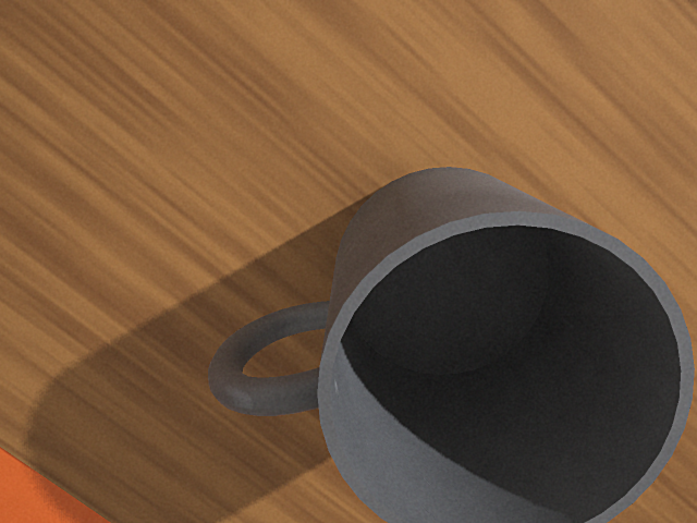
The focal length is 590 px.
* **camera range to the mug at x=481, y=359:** 23.6 cm
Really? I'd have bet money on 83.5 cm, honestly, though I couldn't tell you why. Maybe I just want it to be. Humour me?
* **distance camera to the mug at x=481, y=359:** 23.6 cm
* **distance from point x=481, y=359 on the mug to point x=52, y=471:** 18.9 cm
